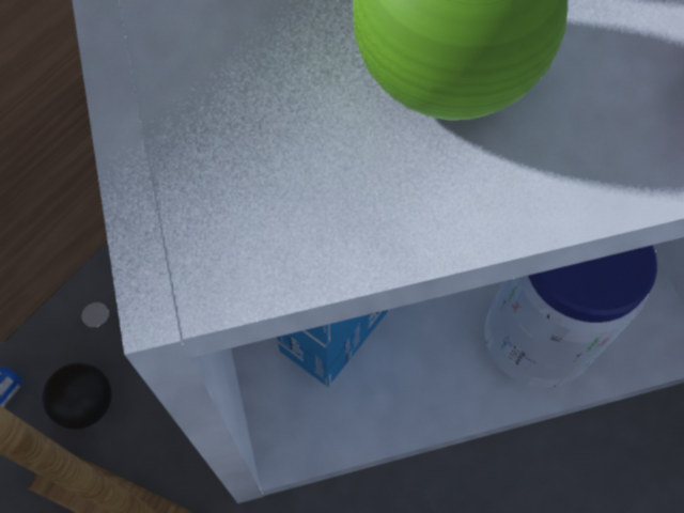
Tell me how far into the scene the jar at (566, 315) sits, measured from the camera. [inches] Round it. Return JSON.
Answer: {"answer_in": 16}
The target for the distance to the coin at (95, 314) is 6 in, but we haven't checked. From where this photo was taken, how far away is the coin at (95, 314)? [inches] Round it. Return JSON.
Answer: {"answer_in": 22}
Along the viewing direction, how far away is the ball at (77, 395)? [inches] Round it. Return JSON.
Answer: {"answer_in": 19}
